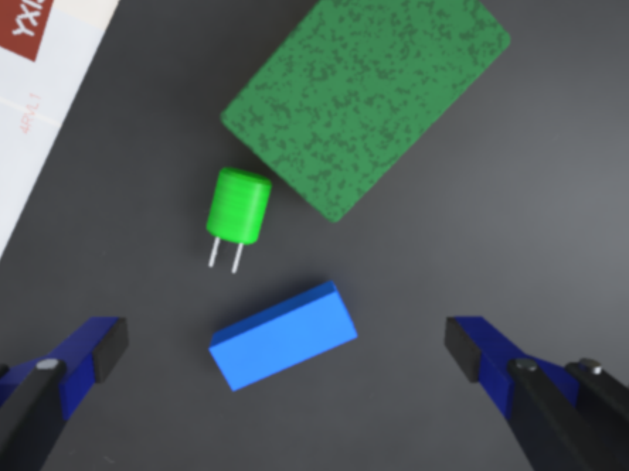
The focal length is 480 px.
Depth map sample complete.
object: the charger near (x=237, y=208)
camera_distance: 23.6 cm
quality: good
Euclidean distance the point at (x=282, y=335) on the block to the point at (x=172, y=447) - 11.2 cm
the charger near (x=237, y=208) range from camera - 23.6 cm
